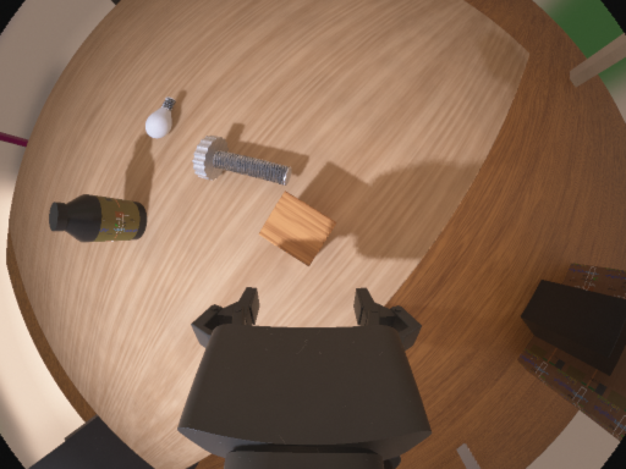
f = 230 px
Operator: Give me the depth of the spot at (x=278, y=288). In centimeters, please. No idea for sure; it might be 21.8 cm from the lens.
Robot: 24.3 cm
